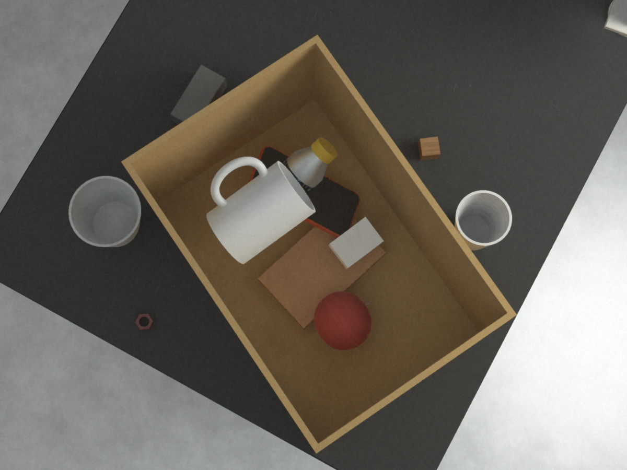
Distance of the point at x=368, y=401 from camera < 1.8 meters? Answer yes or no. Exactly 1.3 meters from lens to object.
Yes.
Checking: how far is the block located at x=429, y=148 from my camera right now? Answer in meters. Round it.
Approximately 1.3 meters.
